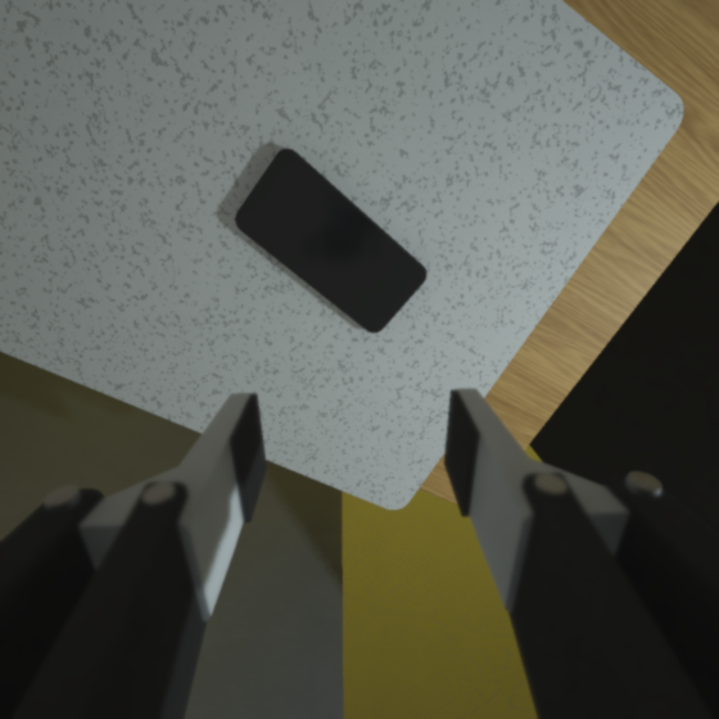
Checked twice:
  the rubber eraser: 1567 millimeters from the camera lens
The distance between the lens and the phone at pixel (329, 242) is 306 millimeters.
